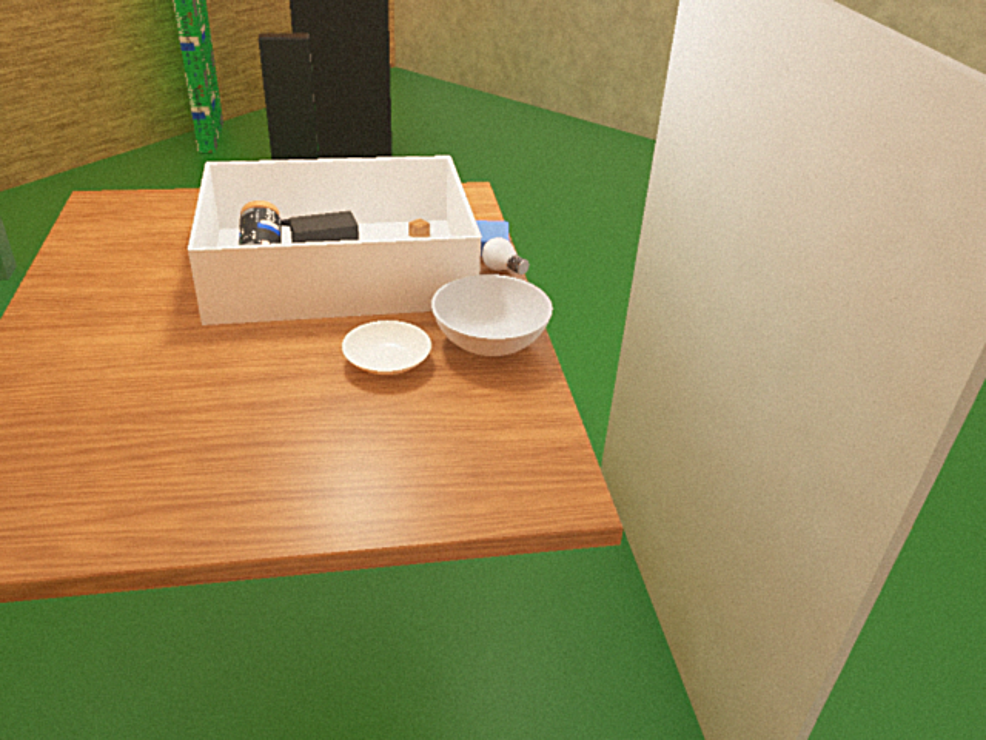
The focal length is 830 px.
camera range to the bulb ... 1324 millimetres
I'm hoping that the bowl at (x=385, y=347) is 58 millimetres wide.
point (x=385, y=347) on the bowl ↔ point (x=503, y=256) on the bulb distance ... 276 millimetres
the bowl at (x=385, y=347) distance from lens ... 1161 millimetres
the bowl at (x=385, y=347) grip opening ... 117 millimetres
